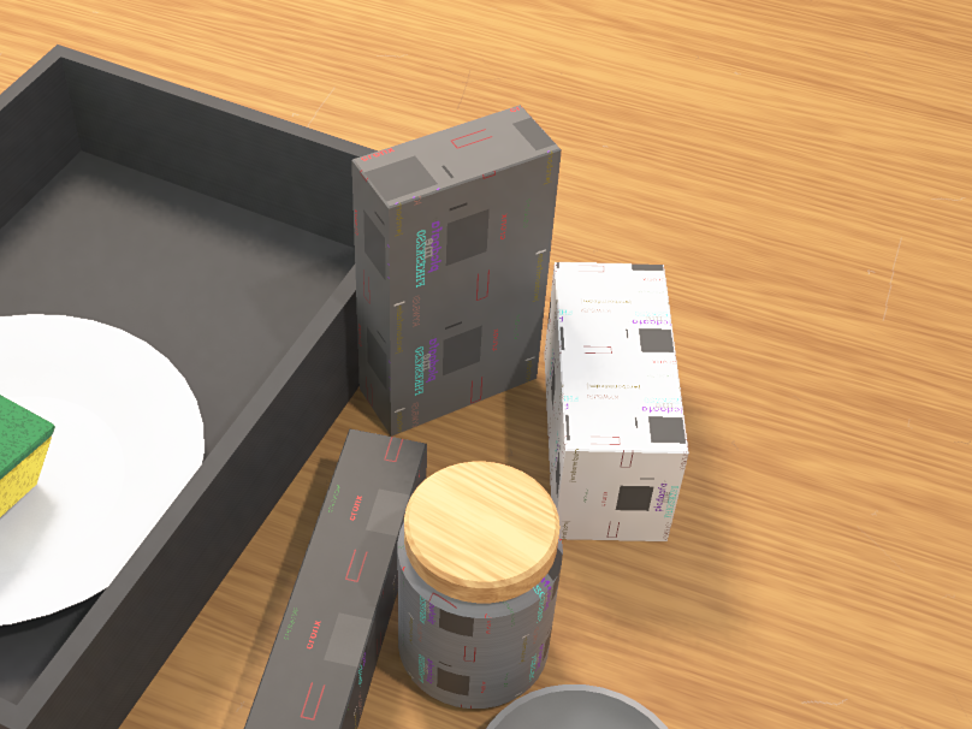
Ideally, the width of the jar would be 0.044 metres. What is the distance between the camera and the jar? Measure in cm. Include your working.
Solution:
Physical span ≈ 6.7 cm
Edges: (398, 585), (557, 585)
Span in pixels = 557 - 398 = 159 px
Focal length ≈ 1410 px
Distance from the camera = focal length × physical span / span in pixels = 1410 × 6.7 / 159 = 59.4 cm
